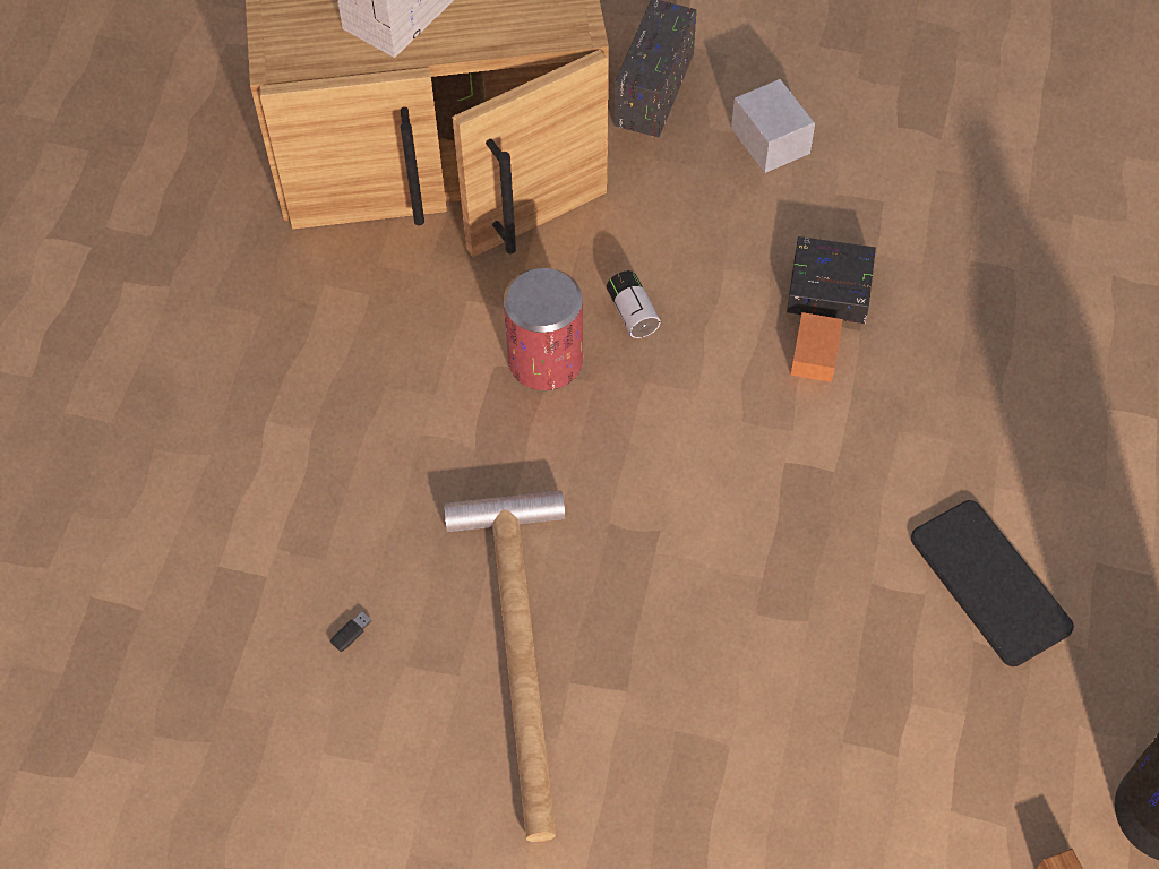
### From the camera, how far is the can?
~1.59 m

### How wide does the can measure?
~0.07 m

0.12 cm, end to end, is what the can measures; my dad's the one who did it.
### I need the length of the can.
About 0.12 m, going by the photo. Is 0.12 cm a typo?

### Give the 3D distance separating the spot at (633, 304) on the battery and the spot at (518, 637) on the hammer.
~0.37 m

